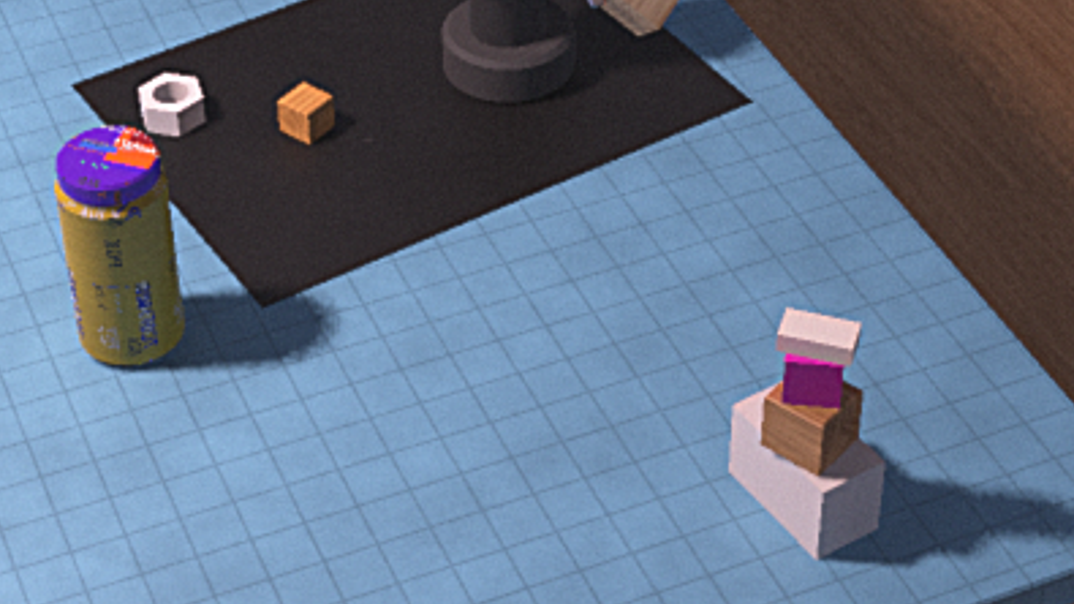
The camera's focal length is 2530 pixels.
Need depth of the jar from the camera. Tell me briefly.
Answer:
Its depth is about 1.43 metres.
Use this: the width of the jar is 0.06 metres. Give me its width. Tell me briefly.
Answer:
0.06 metres wide.
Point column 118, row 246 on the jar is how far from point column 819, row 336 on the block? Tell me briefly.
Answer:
It comes to 0.4 metres.
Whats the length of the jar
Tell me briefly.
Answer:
0.14 metres.
